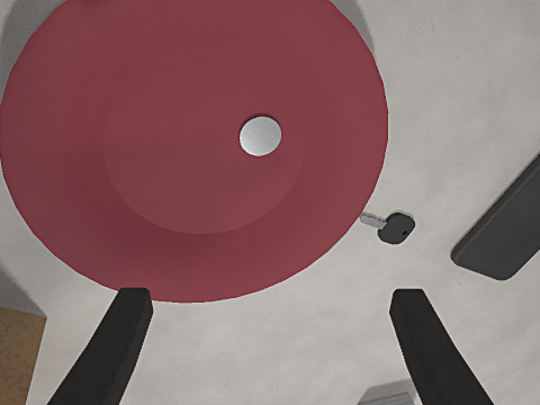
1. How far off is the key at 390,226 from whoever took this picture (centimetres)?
28.2 centimeters
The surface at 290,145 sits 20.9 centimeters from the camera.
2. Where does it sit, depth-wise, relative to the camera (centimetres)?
20.9 centimeters
